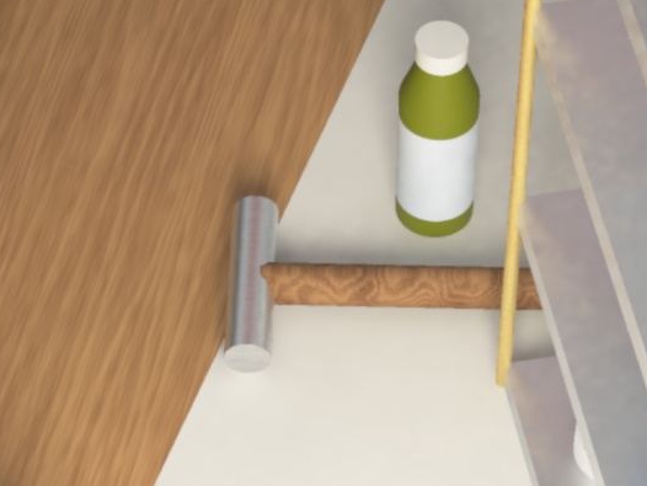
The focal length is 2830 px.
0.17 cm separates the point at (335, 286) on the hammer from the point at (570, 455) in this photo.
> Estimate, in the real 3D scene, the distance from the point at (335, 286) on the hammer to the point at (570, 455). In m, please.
That 0.17 cm doesn't fit this picture. I'd estimate 0.17 m.
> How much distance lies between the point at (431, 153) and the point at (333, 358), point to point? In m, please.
0.13 m.
